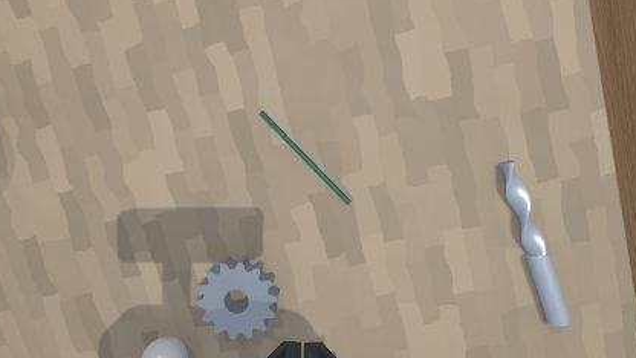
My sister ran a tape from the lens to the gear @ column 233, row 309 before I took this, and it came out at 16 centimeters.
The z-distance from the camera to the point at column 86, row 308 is 16.9 centimeters.
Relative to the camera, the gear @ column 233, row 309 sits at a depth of 16 centimeters.
